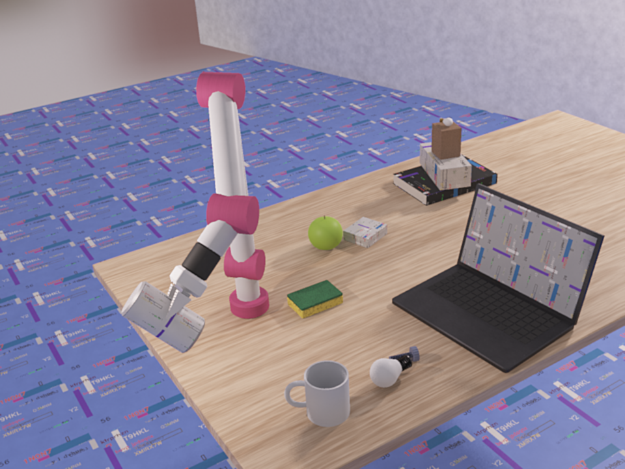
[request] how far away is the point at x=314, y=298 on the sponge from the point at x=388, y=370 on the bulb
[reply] approximately 1 ft
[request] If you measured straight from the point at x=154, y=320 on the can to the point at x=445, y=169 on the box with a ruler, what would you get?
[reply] approximately 3.4 ft
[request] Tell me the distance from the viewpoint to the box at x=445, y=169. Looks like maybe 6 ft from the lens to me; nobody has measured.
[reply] approximately 6.5 ft
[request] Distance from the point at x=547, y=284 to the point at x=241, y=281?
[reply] approximately 2.1 ft
